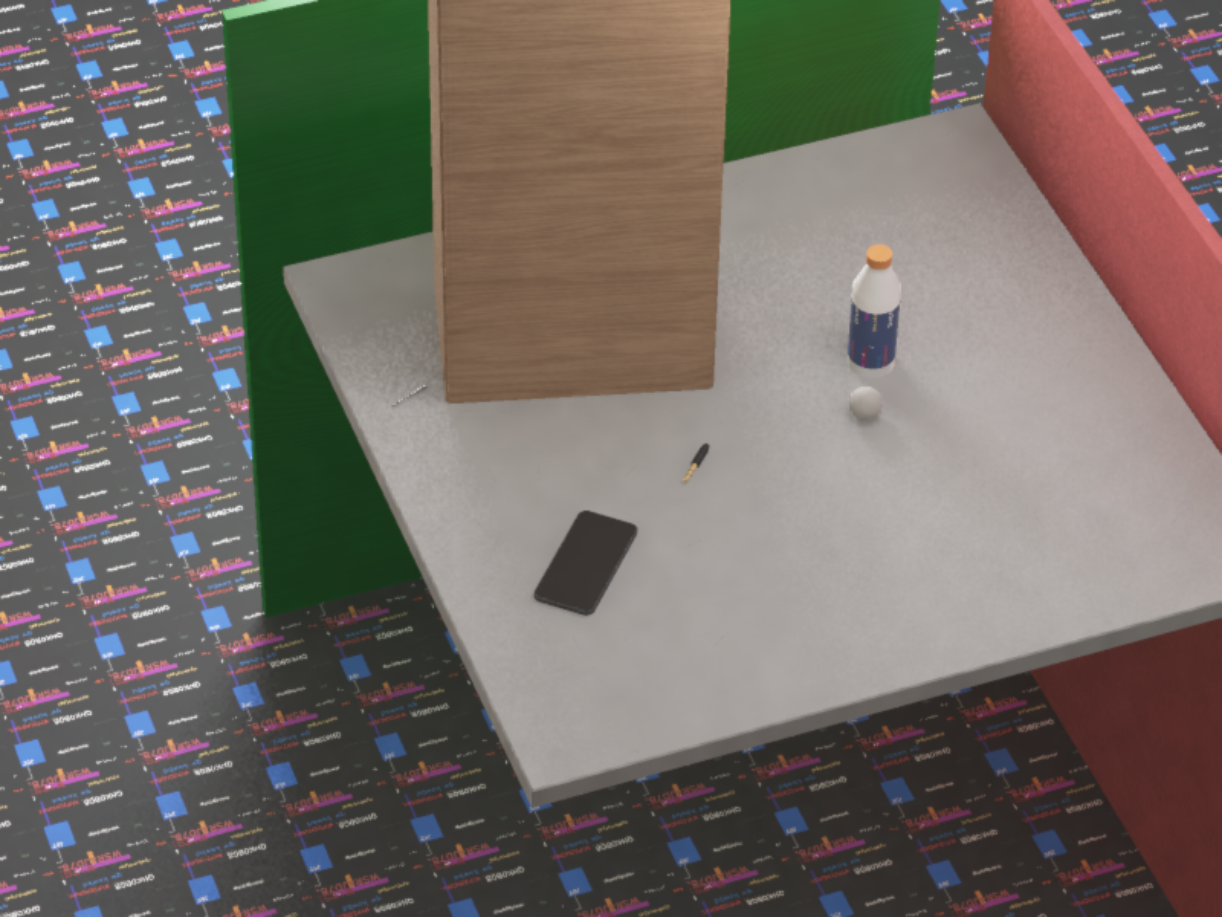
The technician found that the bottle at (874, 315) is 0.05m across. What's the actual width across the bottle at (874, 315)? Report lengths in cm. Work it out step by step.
Actual span: about 5.0 cm (your figure)
There's nothing to calculate: the width is 5.0 cm.
